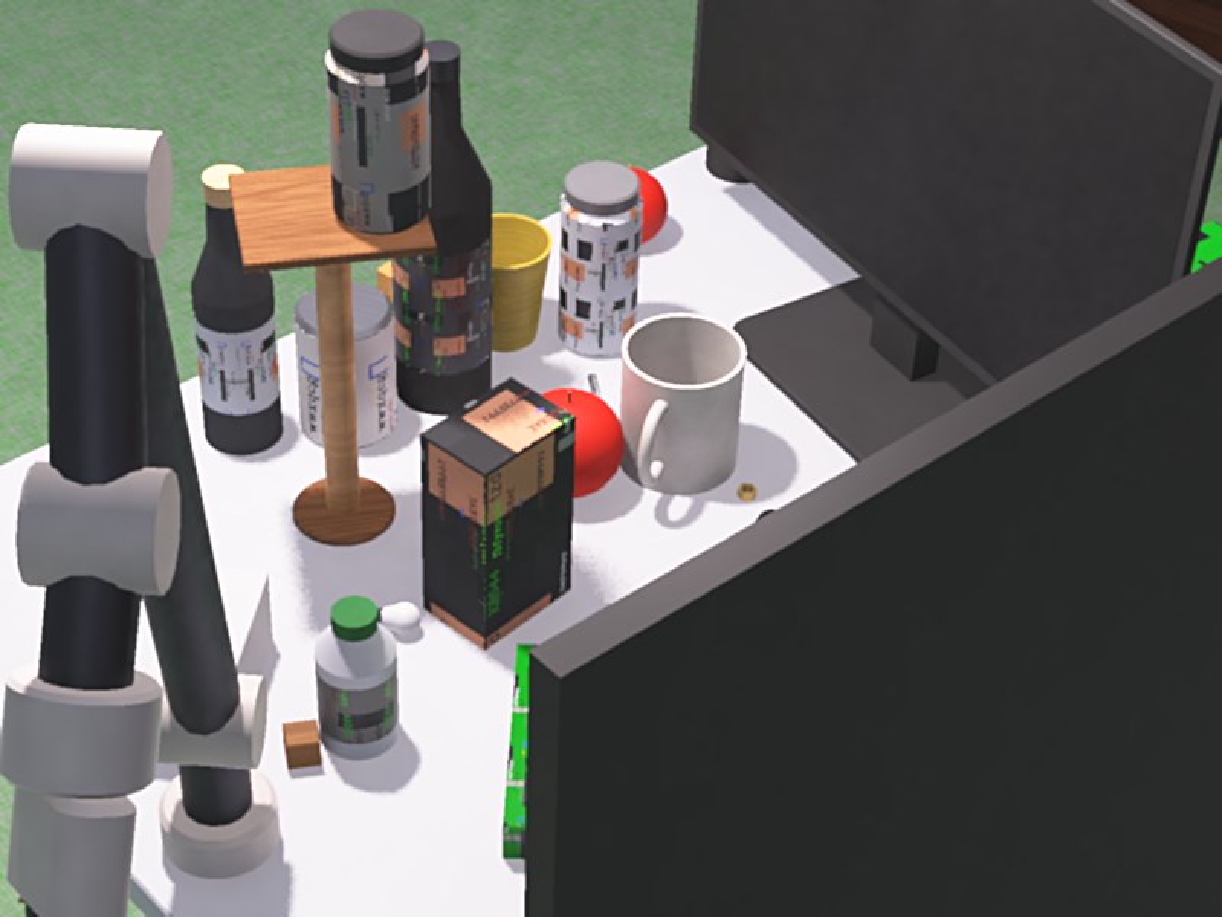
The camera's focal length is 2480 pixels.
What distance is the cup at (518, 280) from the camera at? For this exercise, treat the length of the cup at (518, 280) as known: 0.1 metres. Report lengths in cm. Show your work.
Physical span = 10.0 cm, as given
Edge pixels: (522, 216), (522, 347)
Span in the image = 347 - 216 = 131 px
Depth = focal length × physical span / span in the image = 2480 × 10.0 / 131 = 189.3 cm
